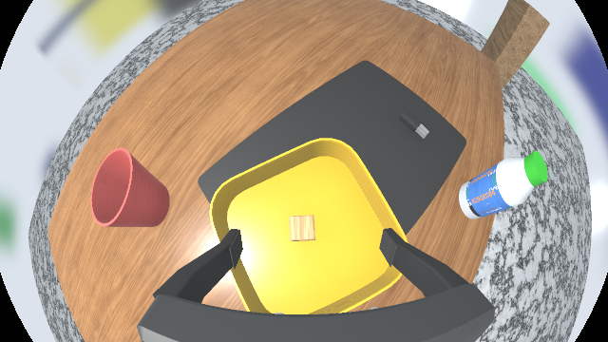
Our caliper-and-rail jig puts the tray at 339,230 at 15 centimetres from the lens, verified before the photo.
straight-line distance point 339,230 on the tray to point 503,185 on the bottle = 14 centimetres
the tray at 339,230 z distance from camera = 15 centimetres
